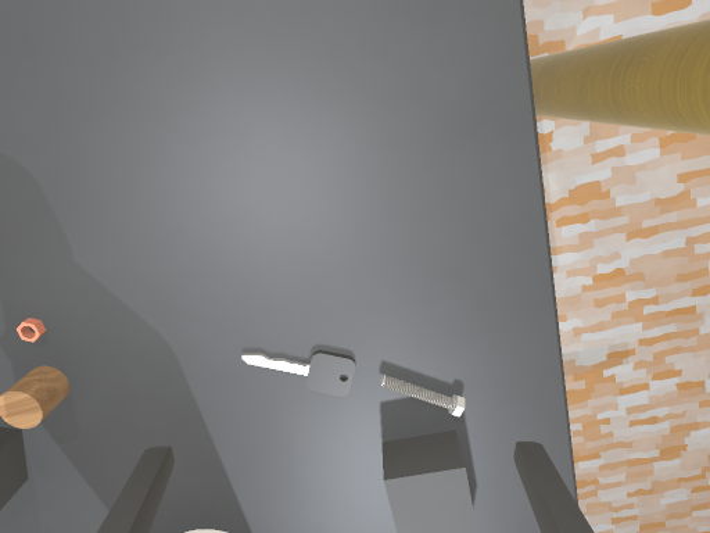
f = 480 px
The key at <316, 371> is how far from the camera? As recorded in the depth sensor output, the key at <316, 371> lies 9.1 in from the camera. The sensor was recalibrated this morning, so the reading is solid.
It's 9.1 in, as stated.
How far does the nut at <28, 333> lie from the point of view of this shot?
9 in from the camera.
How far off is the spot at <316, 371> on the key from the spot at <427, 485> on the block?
It comes to 2.9 in.
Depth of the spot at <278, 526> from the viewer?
Depth: 10.6 in.
